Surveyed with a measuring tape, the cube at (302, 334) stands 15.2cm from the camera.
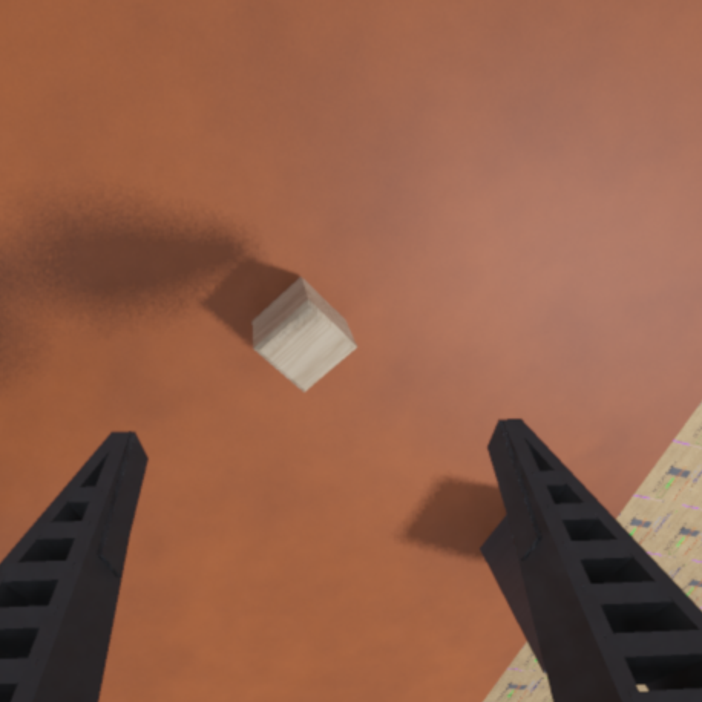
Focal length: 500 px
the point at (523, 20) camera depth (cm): 14.4
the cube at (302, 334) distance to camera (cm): 15.2
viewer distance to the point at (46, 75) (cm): 12.7
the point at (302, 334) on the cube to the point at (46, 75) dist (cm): 10
